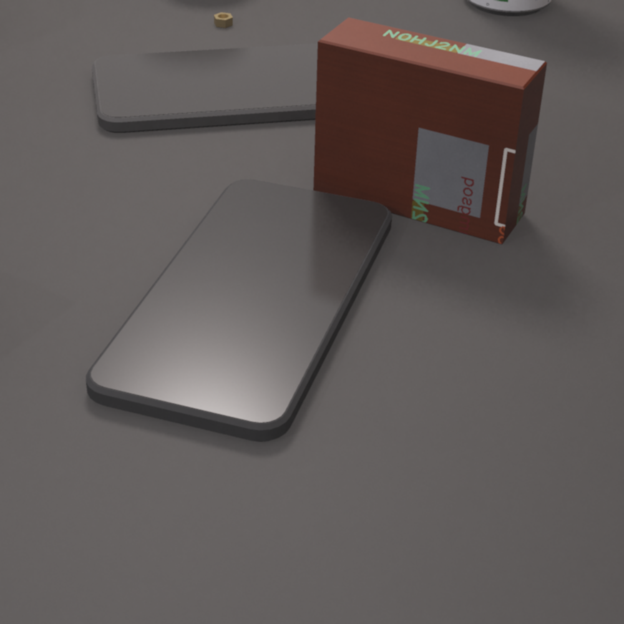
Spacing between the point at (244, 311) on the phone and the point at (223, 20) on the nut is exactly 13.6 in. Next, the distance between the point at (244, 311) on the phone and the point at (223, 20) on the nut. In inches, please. 13.6
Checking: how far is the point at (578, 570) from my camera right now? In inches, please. 17.8
